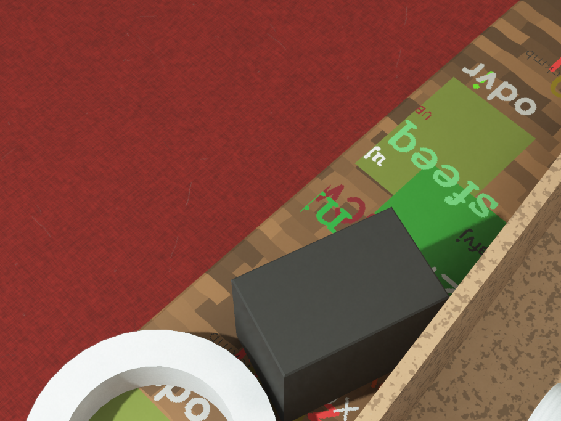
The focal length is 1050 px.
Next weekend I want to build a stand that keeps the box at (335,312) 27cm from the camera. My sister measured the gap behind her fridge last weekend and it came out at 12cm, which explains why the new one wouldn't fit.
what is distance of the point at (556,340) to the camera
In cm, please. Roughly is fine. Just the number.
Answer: 49
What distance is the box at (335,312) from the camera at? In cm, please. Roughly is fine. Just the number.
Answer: 44
